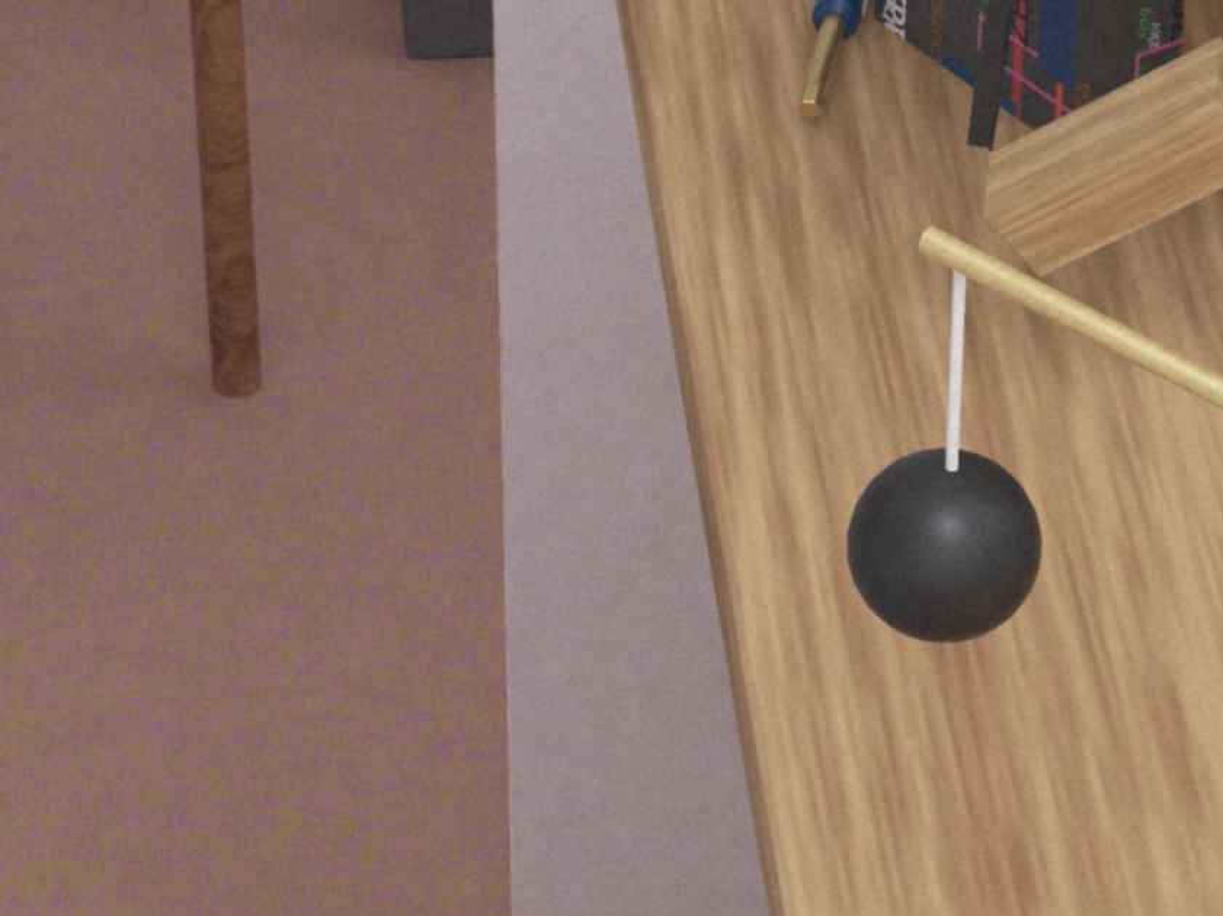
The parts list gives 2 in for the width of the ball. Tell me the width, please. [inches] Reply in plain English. The width across the ball works out to 2 in.
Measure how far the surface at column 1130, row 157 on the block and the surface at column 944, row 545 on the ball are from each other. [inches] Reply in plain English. Going straight from the surface at column 1130, row 157 on the block to the surface at column 944, row 545 on the ball covers 14.2 in.
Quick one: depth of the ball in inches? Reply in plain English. Relative to the camera, the ball sits at a depth of 51.9 in.
